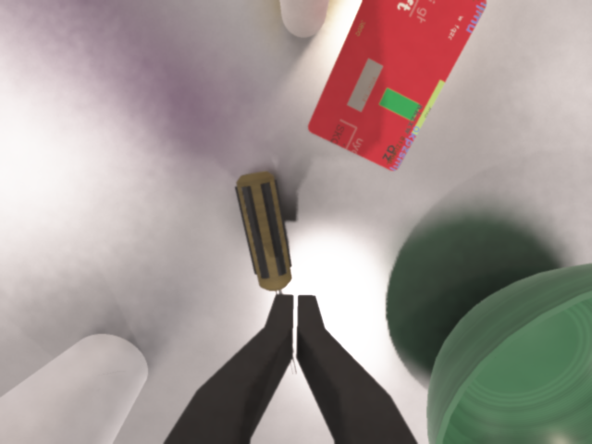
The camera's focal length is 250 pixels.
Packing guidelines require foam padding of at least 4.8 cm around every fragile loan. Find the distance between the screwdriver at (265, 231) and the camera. 12.7 cm
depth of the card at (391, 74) 12.5 cm
